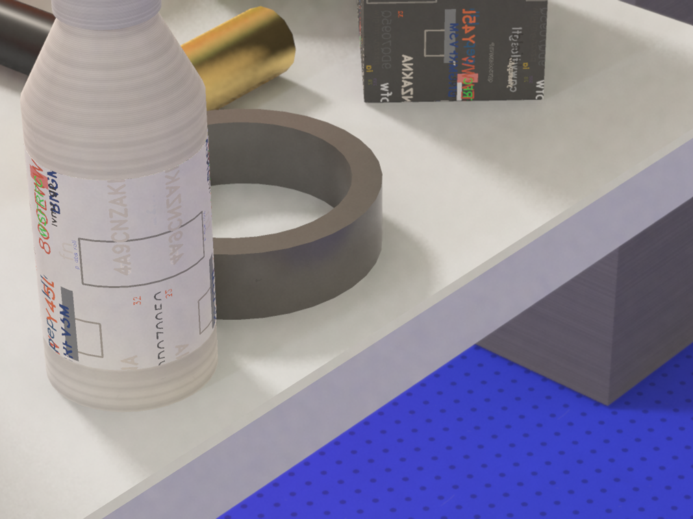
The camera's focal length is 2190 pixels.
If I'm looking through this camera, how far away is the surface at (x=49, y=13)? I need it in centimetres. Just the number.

81.7

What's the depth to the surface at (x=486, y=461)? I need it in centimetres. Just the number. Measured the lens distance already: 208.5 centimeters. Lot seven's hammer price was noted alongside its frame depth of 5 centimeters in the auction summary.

208.5

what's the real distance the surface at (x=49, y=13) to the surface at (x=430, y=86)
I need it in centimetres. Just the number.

14.5

